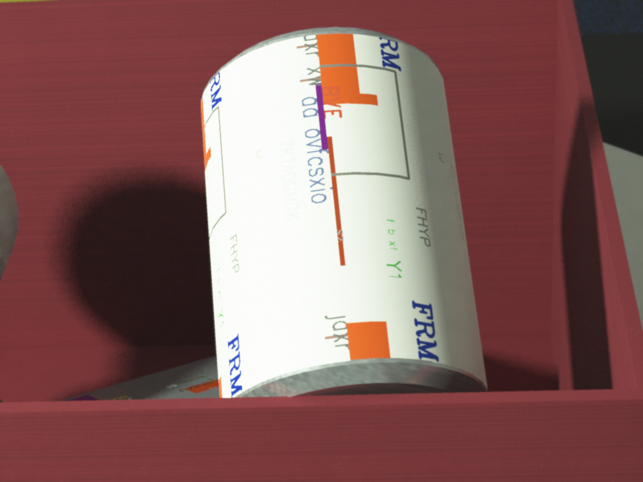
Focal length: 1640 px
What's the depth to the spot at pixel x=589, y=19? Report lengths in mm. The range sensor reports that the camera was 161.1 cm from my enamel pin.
Approximately 2477 millimetres.
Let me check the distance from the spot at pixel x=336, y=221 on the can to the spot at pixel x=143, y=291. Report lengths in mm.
Straight line: 292 millimetres.
